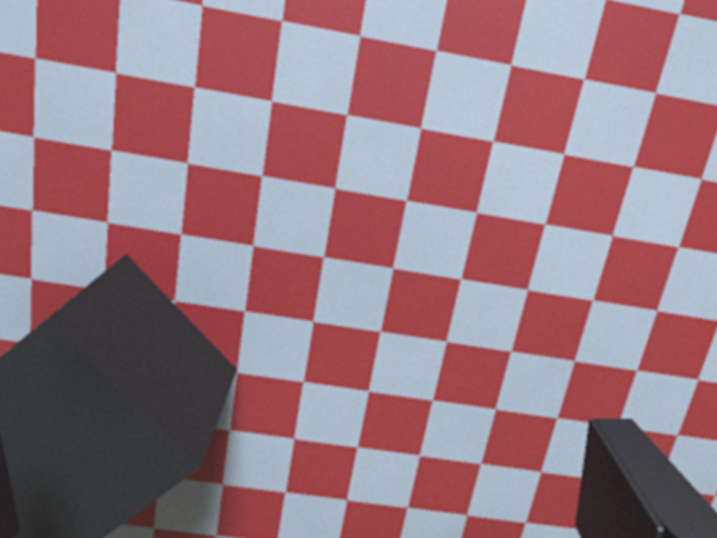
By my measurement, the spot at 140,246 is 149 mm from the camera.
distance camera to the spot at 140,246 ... 149 mm
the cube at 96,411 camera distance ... 117 mm
